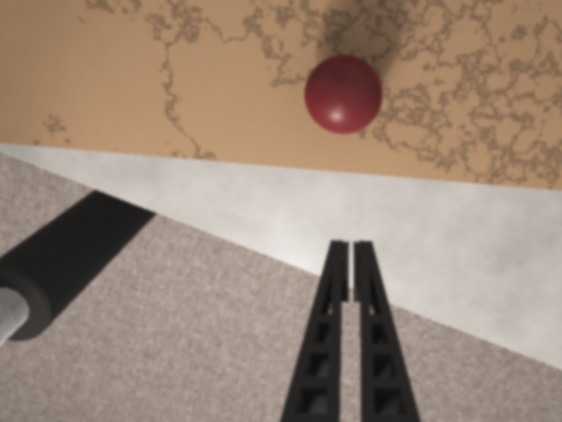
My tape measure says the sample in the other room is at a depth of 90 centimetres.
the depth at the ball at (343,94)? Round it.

42 centimetres

